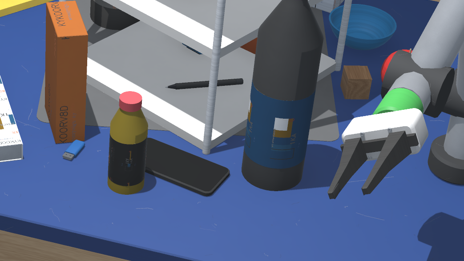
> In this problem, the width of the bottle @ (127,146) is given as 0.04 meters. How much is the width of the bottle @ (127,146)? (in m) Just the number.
0.04
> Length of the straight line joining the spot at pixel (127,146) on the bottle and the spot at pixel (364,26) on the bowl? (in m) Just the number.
0.5
